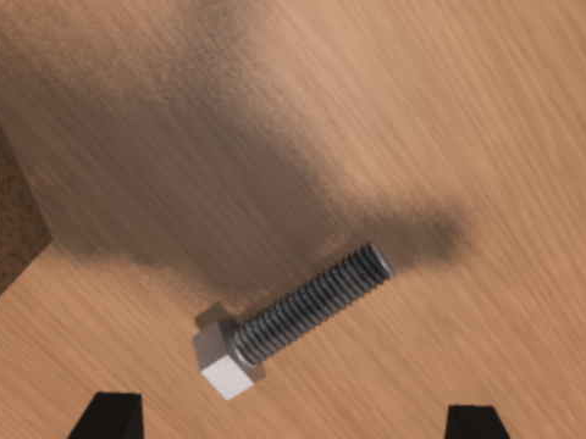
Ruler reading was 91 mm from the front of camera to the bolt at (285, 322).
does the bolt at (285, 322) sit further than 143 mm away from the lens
no

